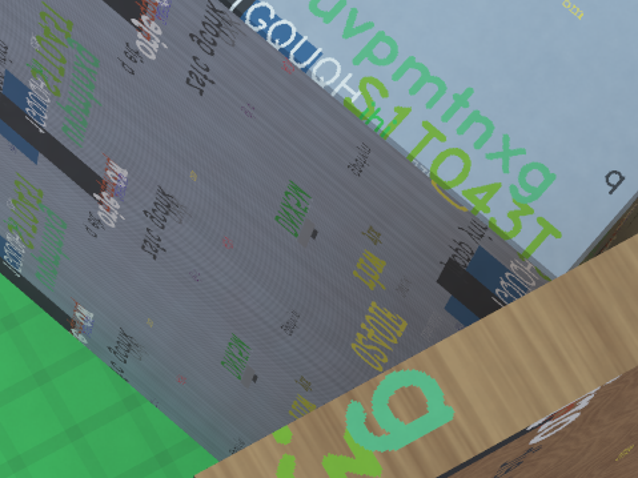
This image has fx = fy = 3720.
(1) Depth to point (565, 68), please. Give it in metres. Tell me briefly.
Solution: The distance between the lens and point (565, 68) is 0.686 m.
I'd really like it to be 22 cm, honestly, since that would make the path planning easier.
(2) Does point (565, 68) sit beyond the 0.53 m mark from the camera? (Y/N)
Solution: Y.
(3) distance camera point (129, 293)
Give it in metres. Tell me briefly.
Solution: The depth of point (129, 293) is 0.866 m.
